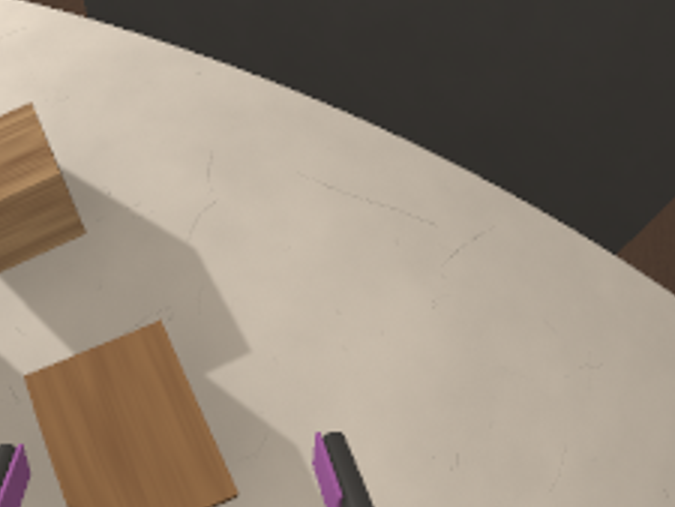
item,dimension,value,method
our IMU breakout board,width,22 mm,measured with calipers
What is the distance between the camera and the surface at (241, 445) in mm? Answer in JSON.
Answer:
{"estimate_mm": 180}
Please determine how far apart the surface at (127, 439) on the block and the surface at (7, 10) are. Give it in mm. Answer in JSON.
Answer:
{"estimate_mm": 295}
